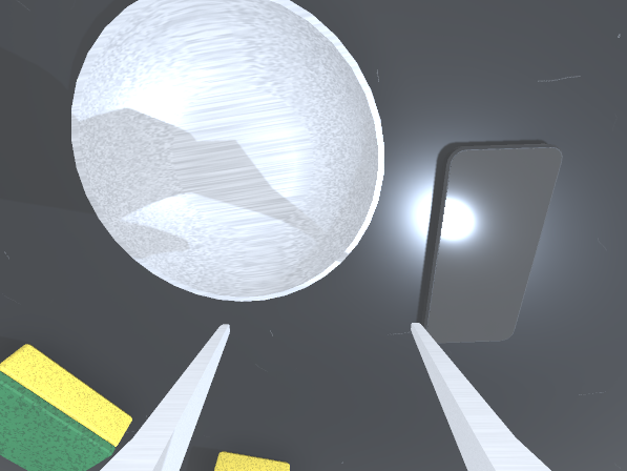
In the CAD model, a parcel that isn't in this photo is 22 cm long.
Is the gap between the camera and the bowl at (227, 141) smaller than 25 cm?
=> Yes.
